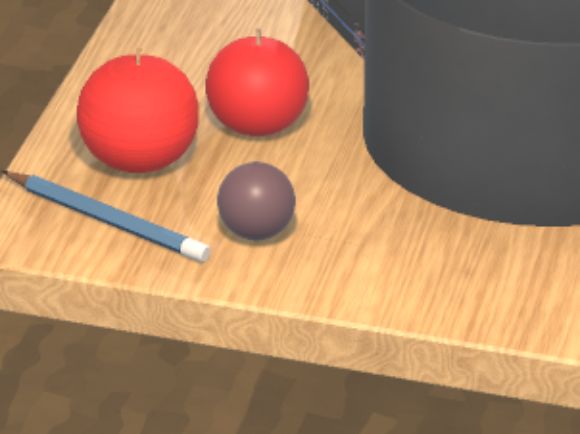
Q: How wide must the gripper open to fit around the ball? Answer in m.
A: 0.04m
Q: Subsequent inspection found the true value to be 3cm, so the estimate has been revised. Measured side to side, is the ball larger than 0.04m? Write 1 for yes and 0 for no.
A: 0
